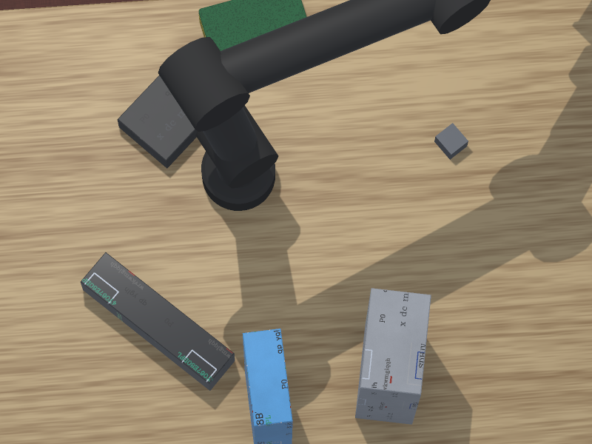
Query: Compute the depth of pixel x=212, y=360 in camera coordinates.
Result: 2.38 m
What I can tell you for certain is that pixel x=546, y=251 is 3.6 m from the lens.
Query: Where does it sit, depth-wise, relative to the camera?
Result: 3.6 m
